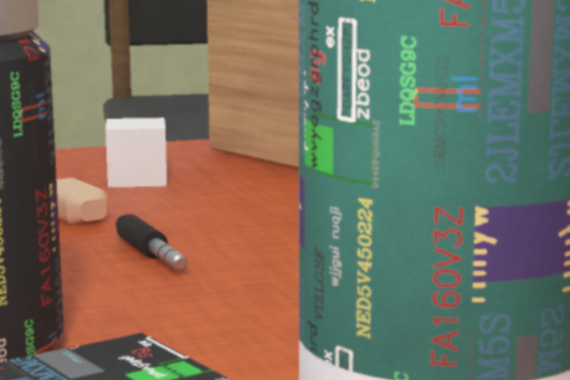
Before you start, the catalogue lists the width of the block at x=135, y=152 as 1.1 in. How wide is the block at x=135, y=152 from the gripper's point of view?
1.1 in
